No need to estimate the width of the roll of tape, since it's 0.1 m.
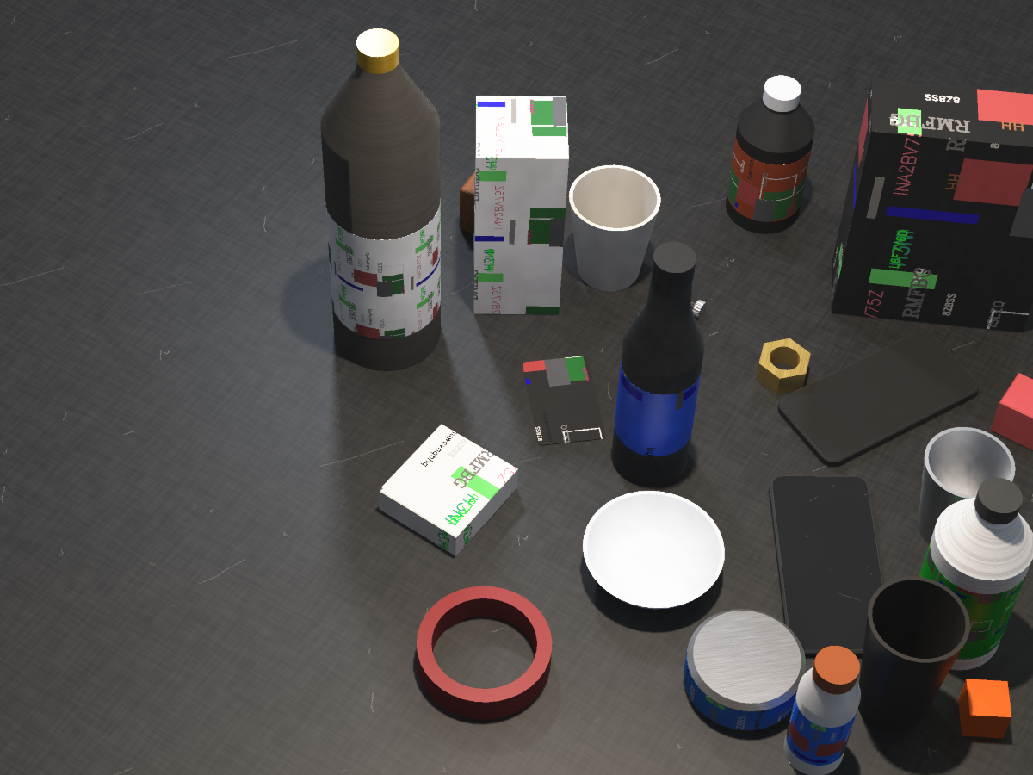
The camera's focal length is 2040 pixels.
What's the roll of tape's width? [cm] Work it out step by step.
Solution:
Real span = 10.0 cm (given)
Answer: 10.0 cm
